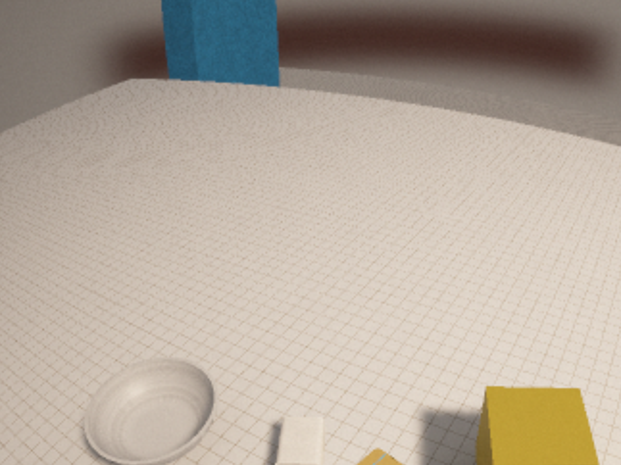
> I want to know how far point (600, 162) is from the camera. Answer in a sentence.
Its depth is about 76.6 centimetres.
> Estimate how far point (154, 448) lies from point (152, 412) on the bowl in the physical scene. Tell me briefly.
Around 3.7 centimetres, point to point.
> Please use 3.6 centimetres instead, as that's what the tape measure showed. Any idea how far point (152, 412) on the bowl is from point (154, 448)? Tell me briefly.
From what you told me, 3.6 centimetres.
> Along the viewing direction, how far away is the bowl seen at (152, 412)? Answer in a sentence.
It's 38.2 centimetres away.
